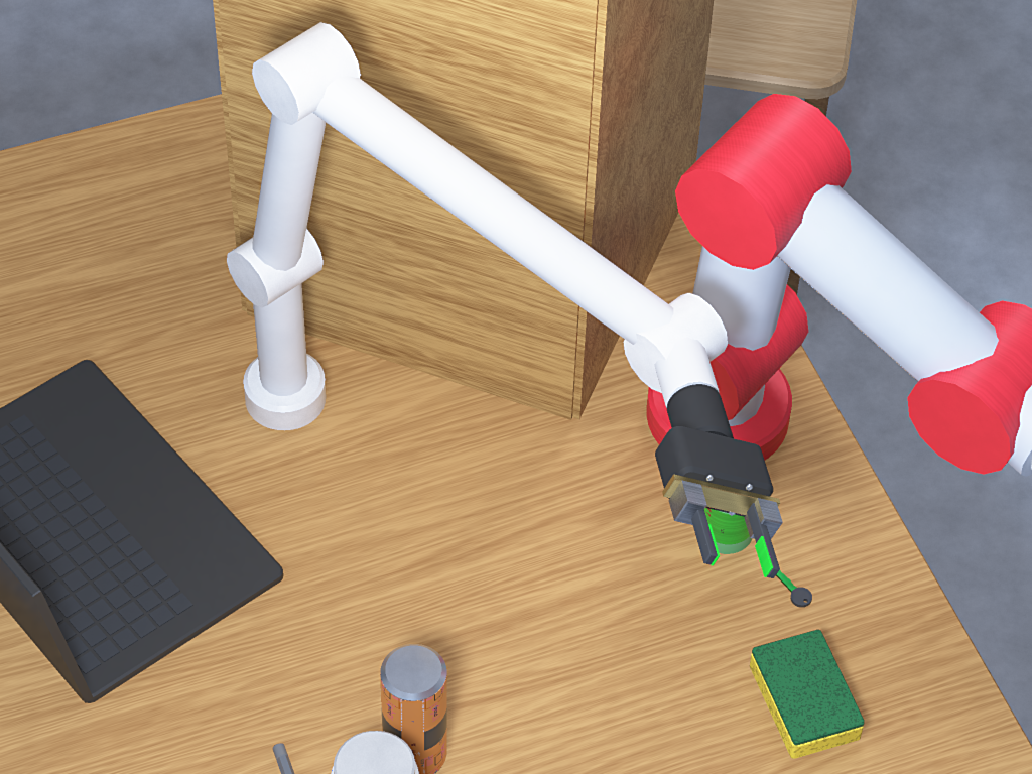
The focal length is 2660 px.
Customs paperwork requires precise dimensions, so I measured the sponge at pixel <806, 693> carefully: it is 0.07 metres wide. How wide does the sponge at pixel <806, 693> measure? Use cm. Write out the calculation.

True size ≈ 7.0 cm, as given
Answer: 7.0 cm
